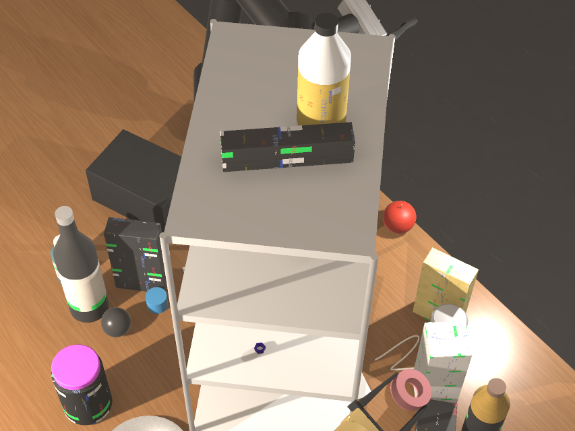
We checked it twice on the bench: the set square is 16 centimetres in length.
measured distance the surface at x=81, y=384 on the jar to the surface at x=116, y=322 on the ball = 20 centimetres
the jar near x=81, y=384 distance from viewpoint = 170 centimetres
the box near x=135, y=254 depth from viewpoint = 188 centimetres
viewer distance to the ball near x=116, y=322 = 188 centimetres
